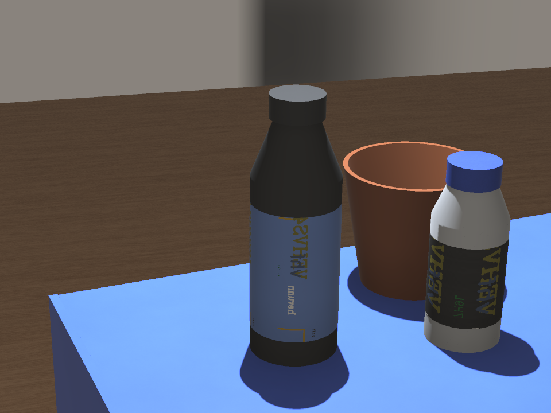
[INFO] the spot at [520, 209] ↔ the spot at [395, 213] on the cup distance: 3.709 m
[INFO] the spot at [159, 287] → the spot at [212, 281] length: 0.033 m
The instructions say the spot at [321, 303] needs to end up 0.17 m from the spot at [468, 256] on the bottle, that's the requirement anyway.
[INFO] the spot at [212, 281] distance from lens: 0.743 m
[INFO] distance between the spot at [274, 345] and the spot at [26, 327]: 2.897 m
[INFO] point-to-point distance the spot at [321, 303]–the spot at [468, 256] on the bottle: 0.083 m
